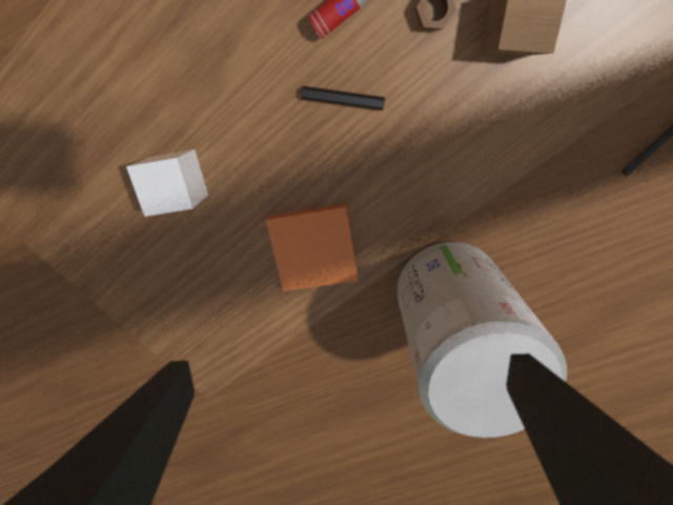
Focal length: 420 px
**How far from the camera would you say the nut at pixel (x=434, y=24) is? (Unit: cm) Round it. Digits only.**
23

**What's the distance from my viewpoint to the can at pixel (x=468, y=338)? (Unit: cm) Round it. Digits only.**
20

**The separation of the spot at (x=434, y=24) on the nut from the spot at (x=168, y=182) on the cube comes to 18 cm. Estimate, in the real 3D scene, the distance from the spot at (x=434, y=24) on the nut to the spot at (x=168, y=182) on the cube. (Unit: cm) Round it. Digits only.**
18

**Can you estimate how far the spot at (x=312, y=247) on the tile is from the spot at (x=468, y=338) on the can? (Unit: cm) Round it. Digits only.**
13

